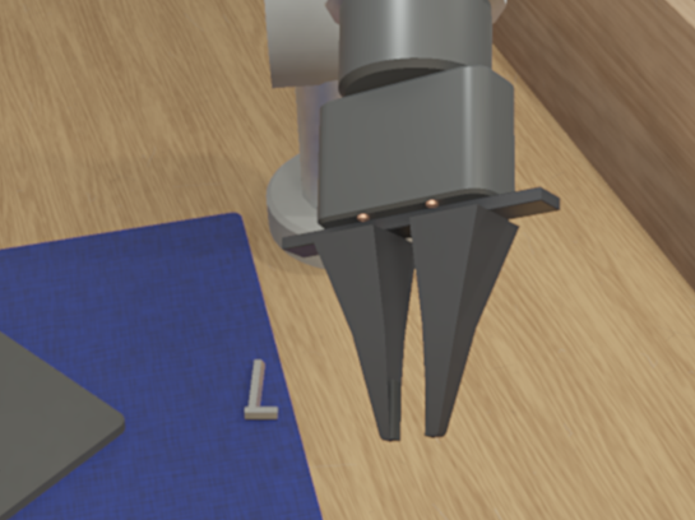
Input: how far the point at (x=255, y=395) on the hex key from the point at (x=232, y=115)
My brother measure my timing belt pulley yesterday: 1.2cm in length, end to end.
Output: around 36.9cm
